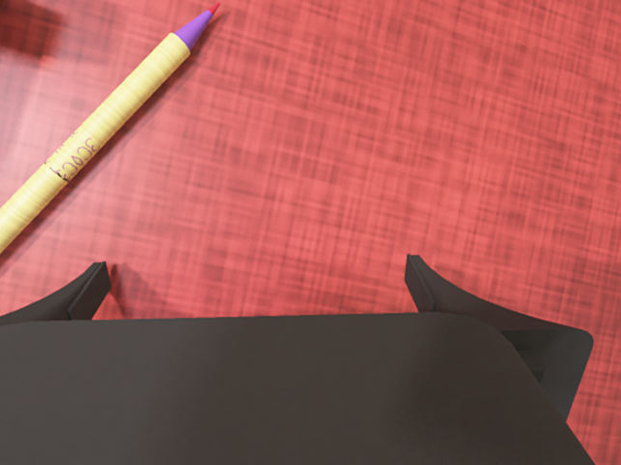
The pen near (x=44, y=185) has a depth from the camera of 13.3 cm.
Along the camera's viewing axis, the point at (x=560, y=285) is 19.5 cm out.
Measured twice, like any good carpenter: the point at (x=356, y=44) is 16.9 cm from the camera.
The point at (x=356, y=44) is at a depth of 16.9 cm.
